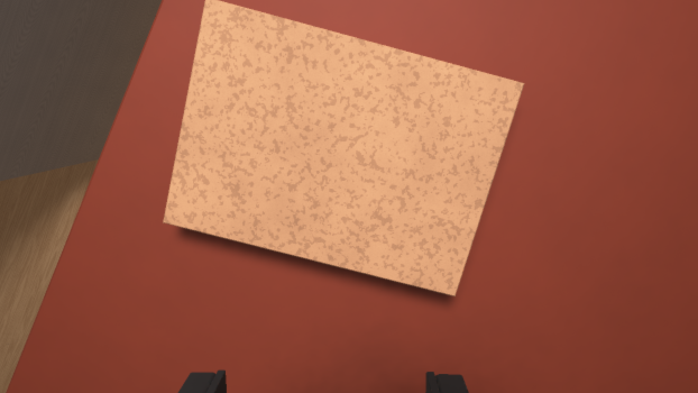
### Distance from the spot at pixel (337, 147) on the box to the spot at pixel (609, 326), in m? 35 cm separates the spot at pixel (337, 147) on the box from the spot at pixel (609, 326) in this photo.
0.35

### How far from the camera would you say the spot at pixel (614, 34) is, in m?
0.449

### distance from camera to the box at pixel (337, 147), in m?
0.423

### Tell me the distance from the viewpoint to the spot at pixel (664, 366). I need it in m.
0.514

